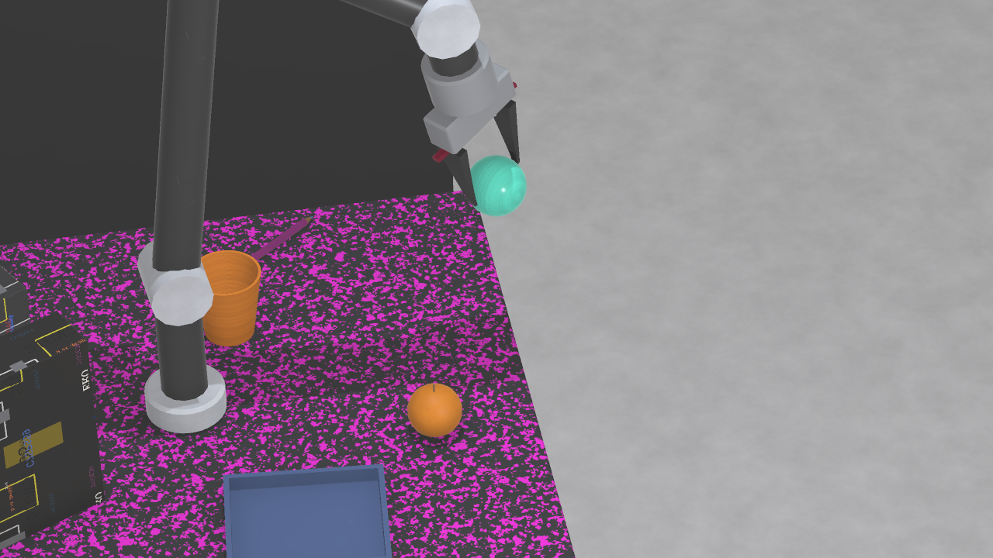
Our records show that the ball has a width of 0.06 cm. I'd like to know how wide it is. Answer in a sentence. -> About 0.06 m, going by the photo. Is 0.06 cm a typo?
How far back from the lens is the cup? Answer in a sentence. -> The camera is 4.09 m from the cup.
